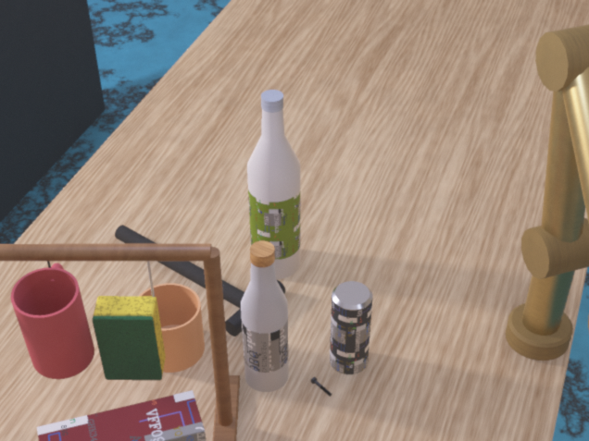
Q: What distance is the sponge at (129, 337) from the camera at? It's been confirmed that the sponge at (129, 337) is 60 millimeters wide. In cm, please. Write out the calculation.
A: Actual span = 6.0 cm (your figure)
Edge pixels: (96, 338), (162, 338)
Apparent span = 162 - 96 = 66 px
Focal length ≈ 930 px
Distance from the camera = focal length * actual span / apparent span = 930 * 6.0 / 66 = 84.5 cm
